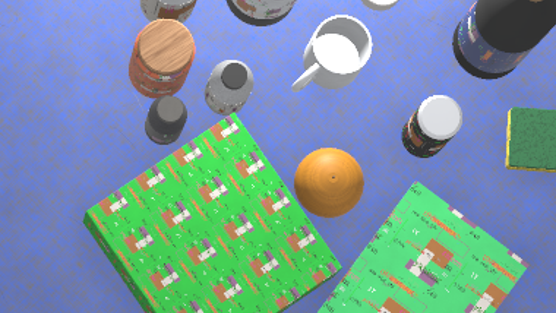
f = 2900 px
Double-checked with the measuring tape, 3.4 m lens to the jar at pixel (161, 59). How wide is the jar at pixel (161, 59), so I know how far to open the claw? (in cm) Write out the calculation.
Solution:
Distance = 340.0 cm, as given
Edge pixels: (134, 48), (189, 69)
Apparent size = √((189 − 134)² + (69 − 48)²) = 59 px
Physical size = distance × apparent size / focal length = 340.0 × 59 / 2900 = 6.9 cm
